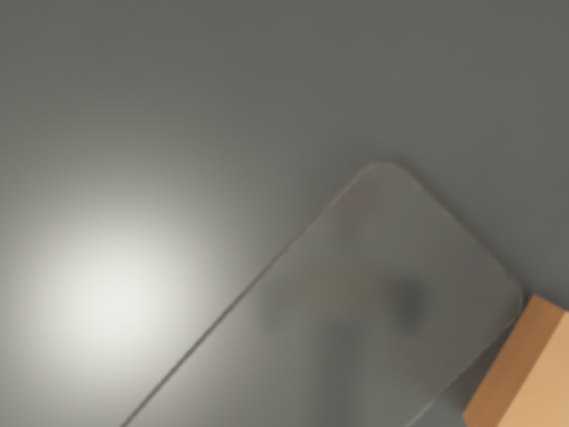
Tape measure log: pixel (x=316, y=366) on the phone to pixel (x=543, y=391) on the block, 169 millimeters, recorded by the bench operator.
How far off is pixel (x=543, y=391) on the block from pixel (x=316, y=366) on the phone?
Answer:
I'll go with the given 169 millimeters.
